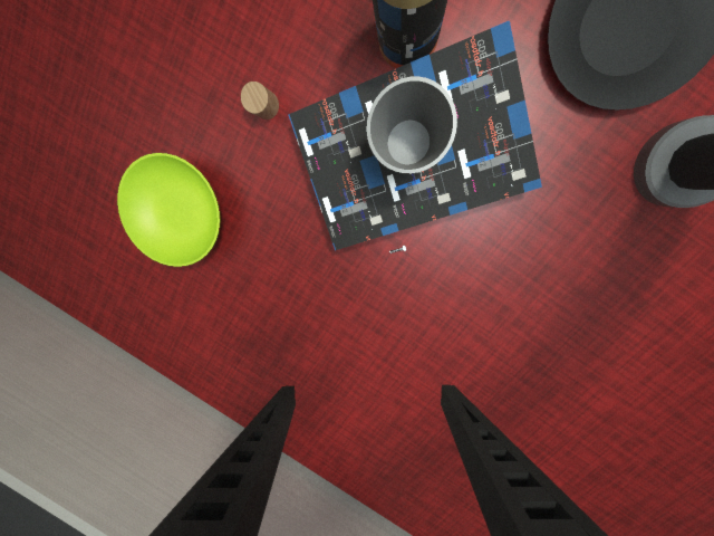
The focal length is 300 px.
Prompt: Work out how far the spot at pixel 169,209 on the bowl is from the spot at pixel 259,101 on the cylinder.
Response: The vector from the spot at pixel 169,209 on the bowl to the spot at pixel 259,101 on the cylinder has a length of 20.3 centimeters.

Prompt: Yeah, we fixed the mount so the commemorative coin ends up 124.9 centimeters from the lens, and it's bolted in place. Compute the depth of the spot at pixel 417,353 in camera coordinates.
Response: The depth of the spot at pixel 417,353 is 42.2 centimeters.

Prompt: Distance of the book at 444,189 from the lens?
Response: In camera coordinates, the book at 444,189 has a depth of 33.1 centimeters.

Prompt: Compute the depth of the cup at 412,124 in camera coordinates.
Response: The camera is separated from the cup at 412,124 by 31.6 centimeters.

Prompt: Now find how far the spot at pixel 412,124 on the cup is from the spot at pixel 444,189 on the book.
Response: The segment joining the spot at pixel 444,189 on the book and the spot at pixel 412,124 on the cup has a length of 7.7 centimeters.

